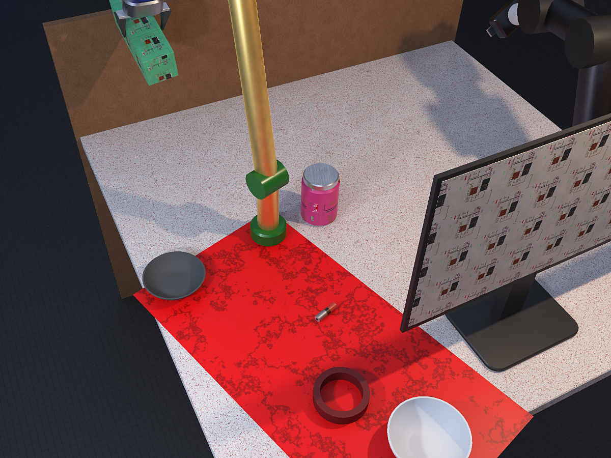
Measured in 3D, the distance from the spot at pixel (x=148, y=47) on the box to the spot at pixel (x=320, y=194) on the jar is 465 mm.
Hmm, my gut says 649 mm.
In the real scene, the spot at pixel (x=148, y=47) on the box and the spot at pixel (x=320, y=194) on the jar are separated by 465 mm, point to point.
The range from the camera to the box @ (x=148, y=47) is 1345 mm.
